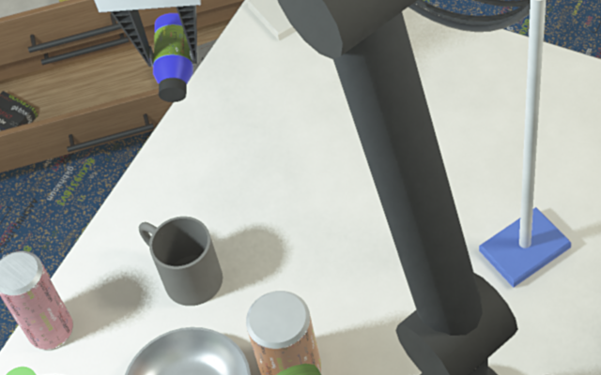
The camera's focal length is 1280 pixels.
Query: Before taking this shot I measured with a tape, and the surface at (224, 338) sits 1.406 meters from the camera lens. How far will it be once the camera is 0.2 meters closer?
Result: Going by the figure you gave, it's 1.206 meters.
